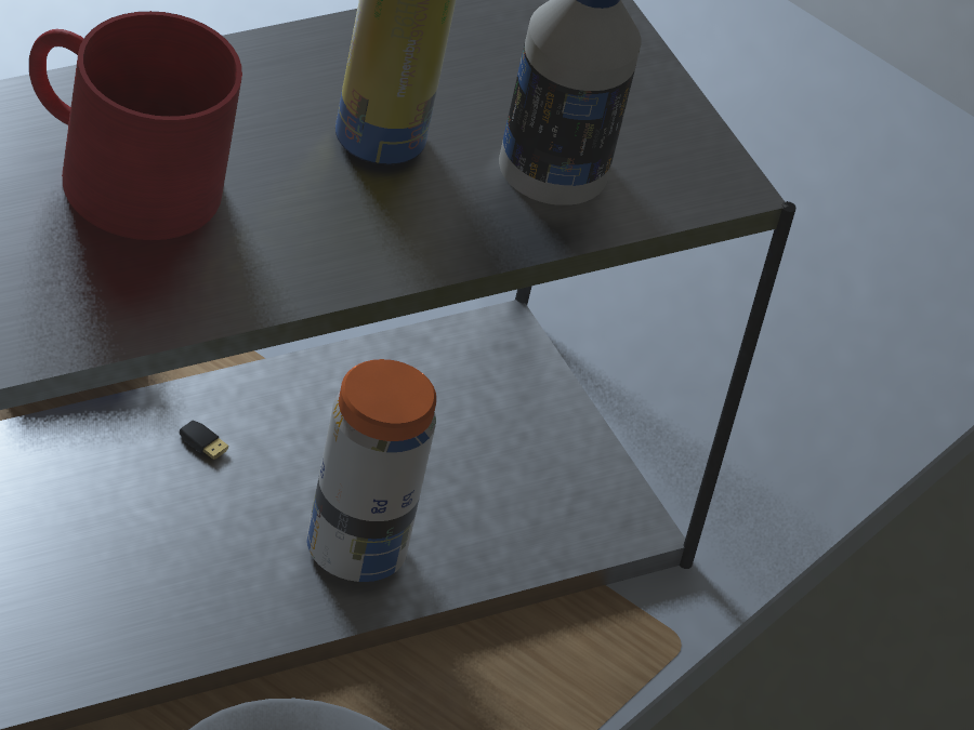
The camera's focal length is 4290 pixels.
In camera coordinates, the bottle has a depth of 2.4 meters.
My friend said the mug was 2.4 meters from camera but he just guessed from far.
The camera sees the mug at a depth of 2.3 meters.
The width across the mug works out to 0.1 meters.
